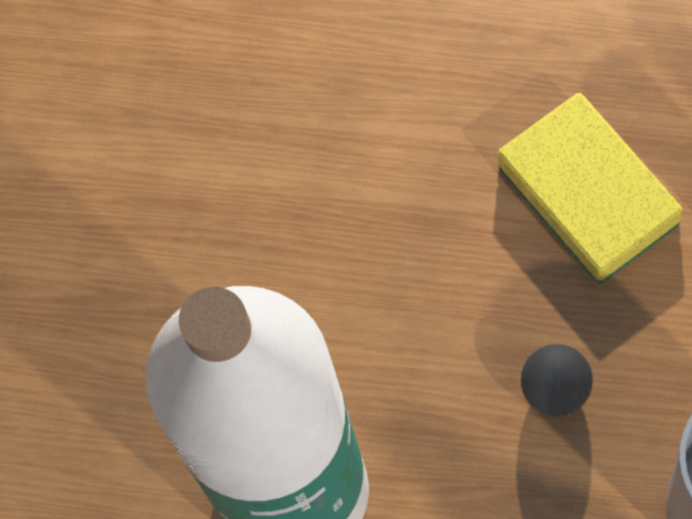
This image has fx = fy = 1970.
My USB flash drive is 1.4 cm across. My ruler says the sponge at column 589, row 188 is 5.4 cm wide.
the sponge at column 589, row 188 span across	5.4 cm.
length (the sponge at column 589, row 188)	8.1 cm.
